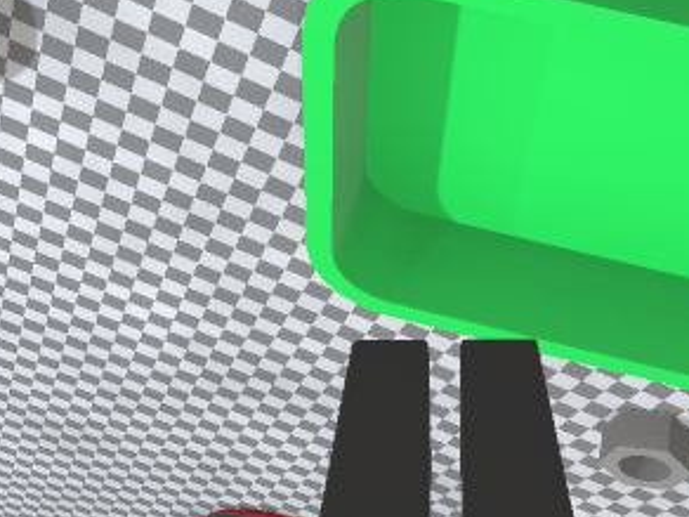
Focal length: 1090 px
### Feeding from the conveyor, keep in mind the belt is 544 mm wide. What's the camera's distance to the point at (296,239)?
Approx. 316 mm

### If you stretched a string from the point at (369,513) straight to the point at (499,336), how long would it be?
Approx. 165 mm

